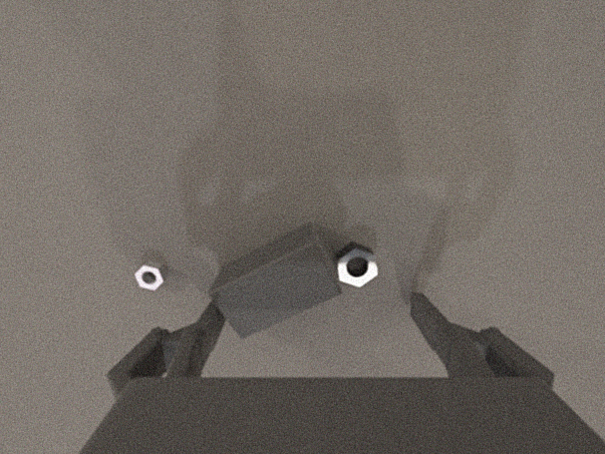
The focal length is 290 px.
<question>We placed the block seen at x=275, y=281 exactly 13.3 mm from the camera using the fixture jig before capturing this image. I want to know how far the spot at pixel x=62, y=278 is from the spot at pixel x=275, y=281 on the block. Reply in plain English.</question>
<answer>Just about 12.7 cm.</answer>
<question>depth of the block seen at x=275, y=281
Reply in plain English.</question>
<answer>It looks closer to 13.3 cm, so I'd double-check that 13.3 mm.</answer>
